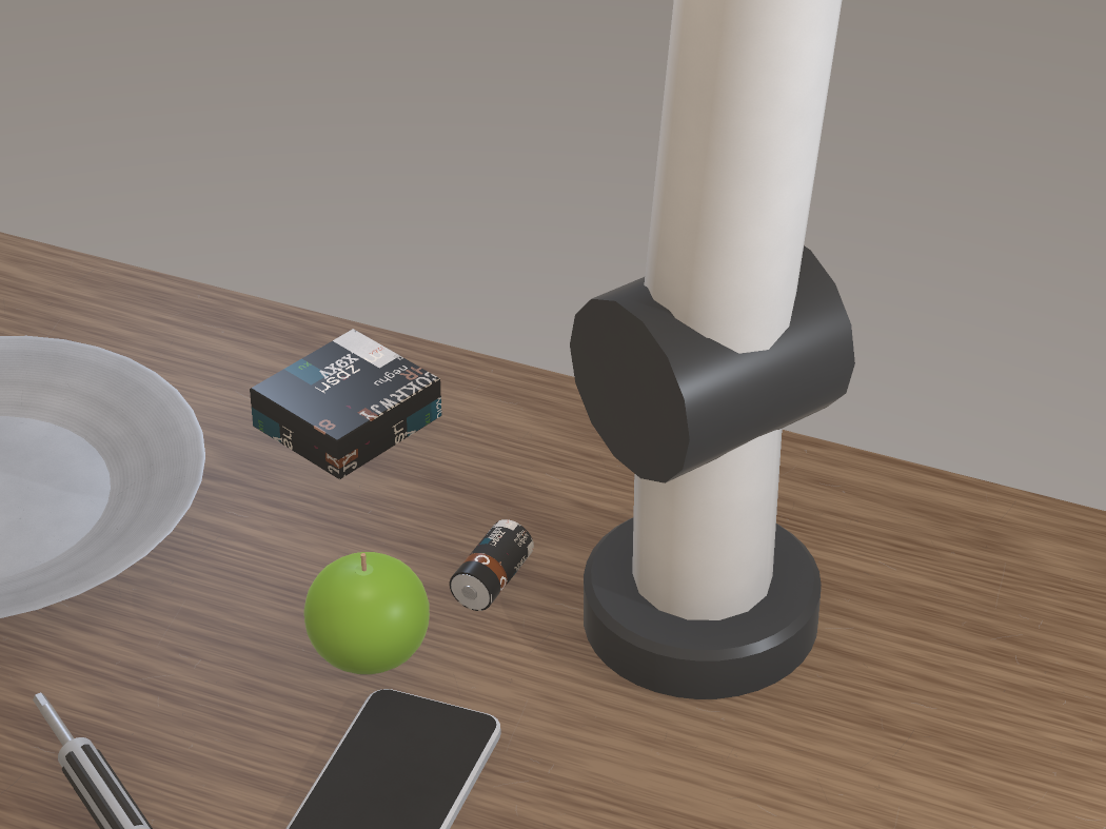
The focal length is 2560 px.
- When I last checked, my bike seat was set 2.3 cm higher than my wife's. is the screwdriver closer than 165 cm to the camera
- yes
